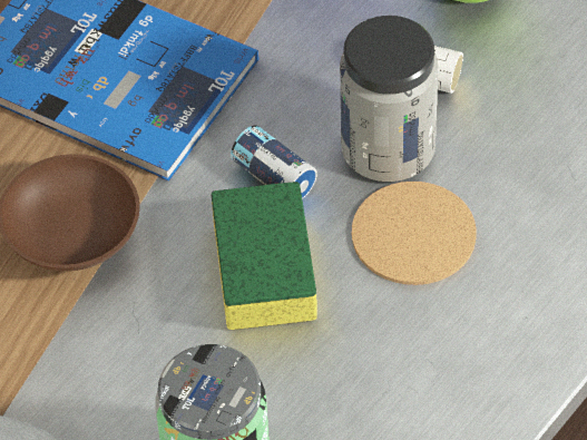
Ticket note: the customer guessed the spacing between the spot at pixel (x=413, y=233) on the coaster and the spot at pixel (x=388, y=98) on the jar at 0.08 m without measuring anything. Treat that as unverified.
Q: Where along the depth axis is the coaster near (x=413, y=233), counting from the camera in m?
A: 1.82 m
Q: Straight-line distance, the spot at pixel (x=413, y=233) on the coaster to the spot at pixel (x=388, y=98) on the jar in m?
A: 0.11 m
